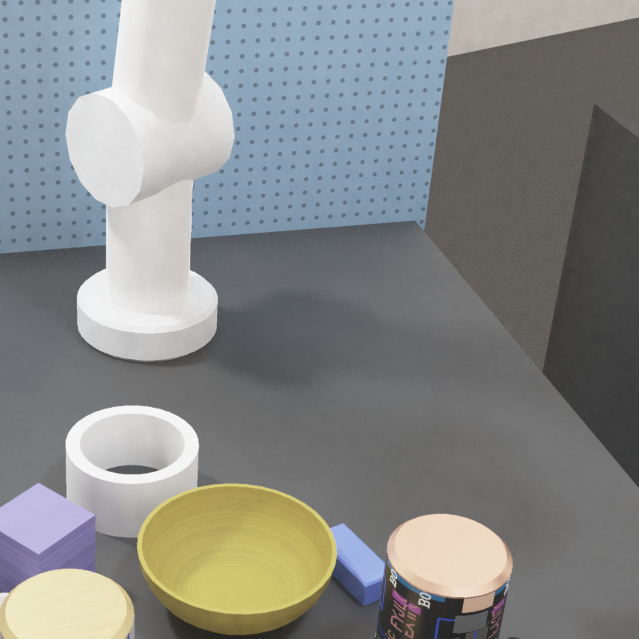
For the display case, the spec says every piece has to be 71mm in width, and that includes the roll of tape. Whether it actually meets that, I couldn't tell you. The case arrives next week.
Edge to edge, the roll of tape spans 93mm.
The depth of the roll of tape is 1029mm.
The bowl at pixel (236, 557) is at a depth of 944mm.
